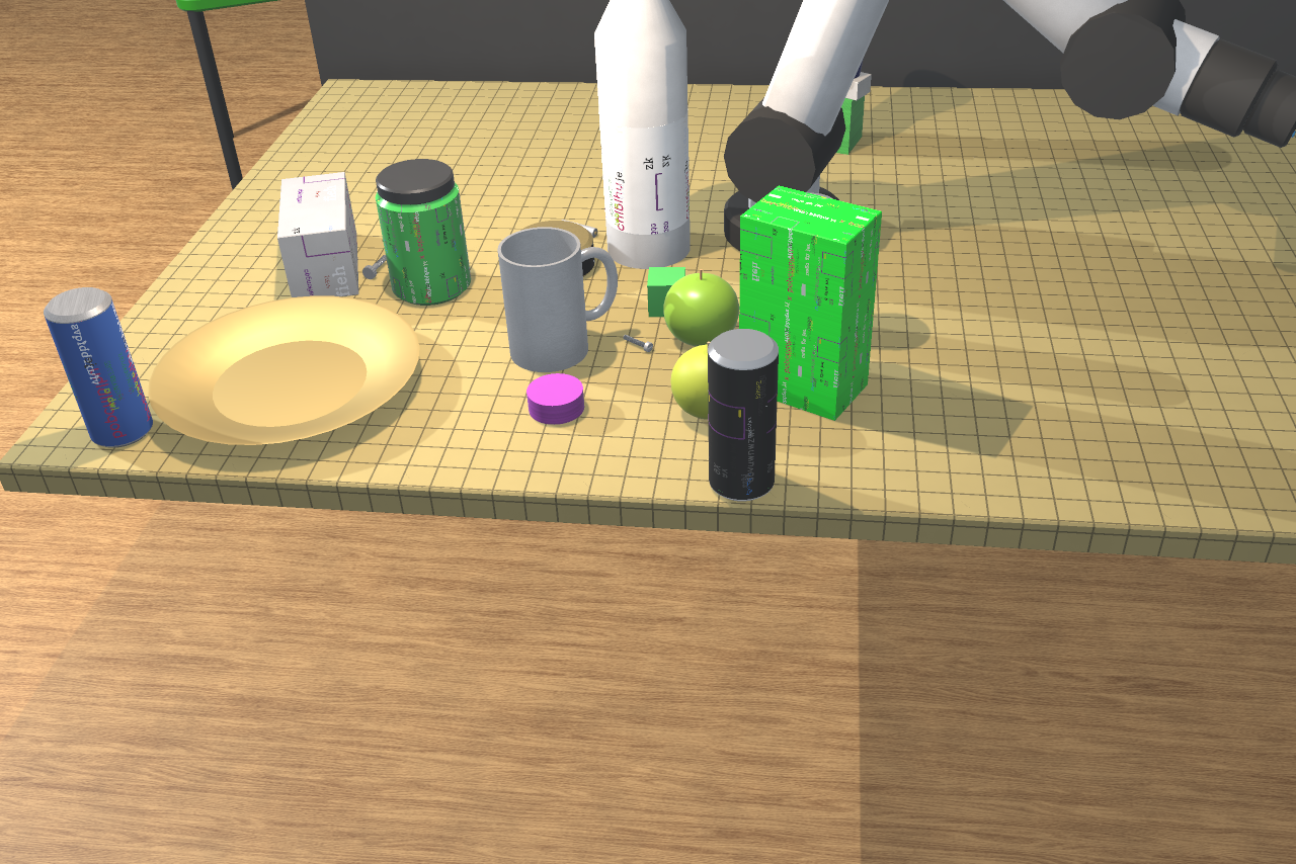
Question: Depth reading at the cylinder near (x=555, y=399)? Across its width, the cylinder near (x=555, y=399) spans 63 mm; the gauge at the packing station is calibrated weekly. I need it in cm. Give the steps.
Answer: True span = 6.3 cm (given)
Edges: (528, 399), (583, 399)
Span in the image = 583 - 528 = 55 px
Focal length ≈ 1260 px
Depth = focal length · true span / span in the image = 1260 · 6.3 / 55 = 144.3 cm
